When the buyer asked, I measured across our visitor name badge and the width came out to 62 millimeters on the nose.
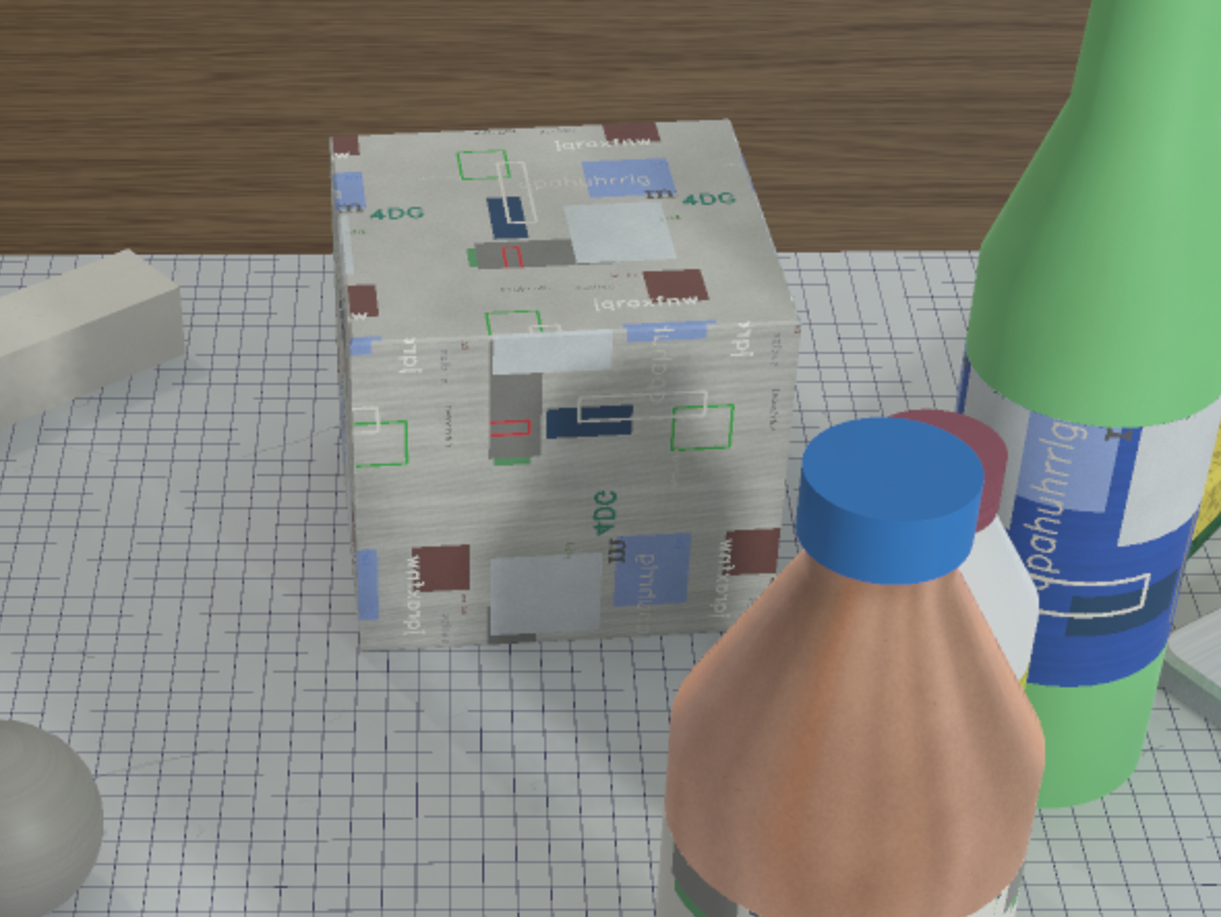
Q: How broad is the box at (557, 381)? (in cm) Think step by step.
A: Distance ≈ 63.6 cm
Edge pixels: (340, 394), (795, 374)
Size in pixels = sqrt((795 - 340)^2 + (394 - 374)^2) = 455 px
Focal length ≈ 2540 px
Physical size = distance * size in pixels / focal length = 63.6 * 455 / 2540 = 11.4 cm
